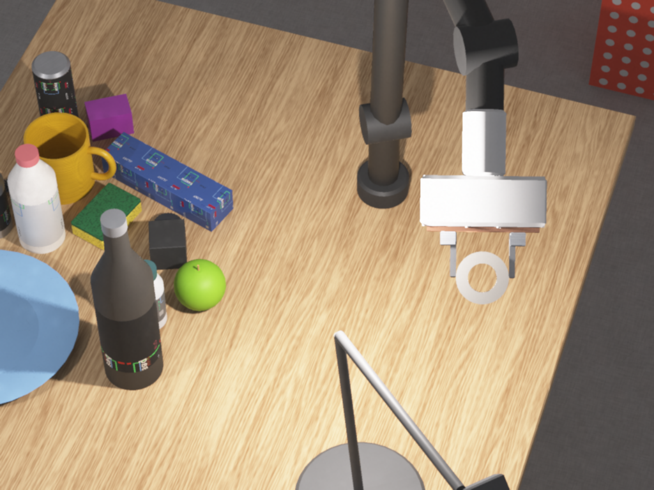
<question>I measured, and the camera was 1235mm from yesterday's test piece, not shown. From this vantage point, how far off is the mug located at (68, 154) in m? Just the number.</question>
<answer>2.64</answer>
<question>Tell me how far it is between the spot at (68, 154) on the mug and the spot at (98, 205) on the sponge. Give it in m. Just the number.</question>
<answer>0.12</answer>
